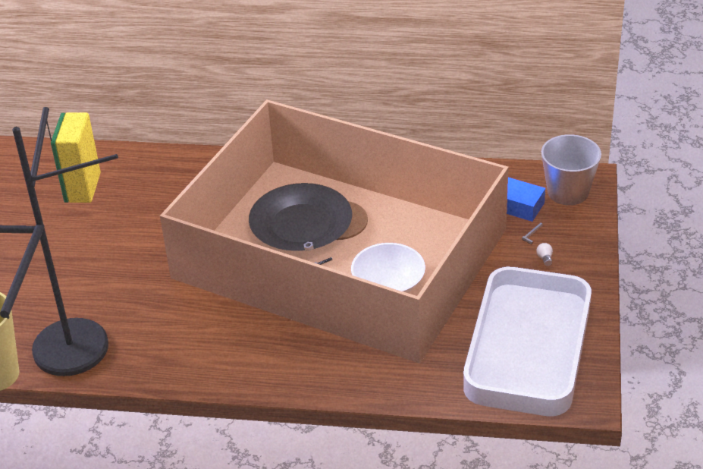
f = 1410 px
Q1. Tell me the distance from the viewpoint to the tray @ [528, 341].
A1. roughly 1.92 meters

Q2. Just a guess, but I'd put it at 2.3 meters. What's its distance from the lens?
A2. roughly 1.92 meters

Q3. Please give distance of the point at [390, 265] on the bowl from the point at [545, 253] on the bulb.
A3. roughly 0.22 meters

